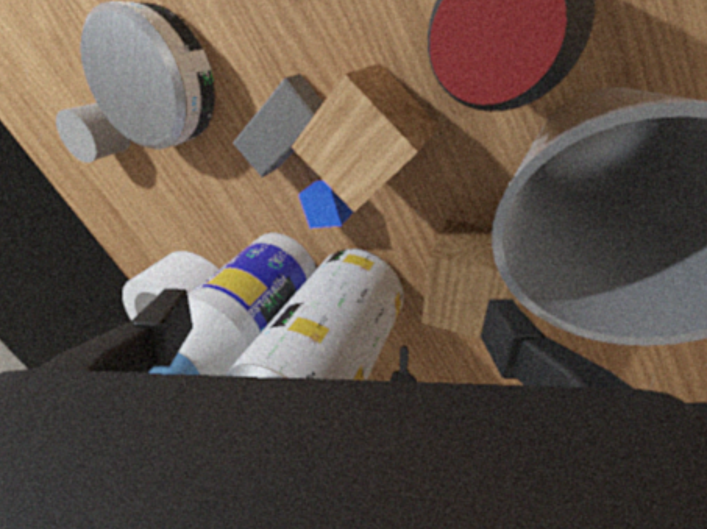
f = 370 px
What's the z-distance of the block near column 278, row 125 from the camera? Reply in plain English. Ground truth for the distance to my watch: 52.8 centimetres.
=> Roughly 21.5 centimetres.
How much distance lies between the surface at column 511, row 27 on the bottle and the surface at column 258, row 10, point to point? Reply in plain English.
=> Straight line: 17.3 centimetres.
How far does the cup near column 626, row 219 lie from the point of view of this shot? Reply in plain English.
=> Maybe 16.1 centimetres.
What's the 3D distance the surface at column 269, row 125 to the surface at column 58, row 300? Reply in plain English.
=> Roughly 278.5 centimetres.
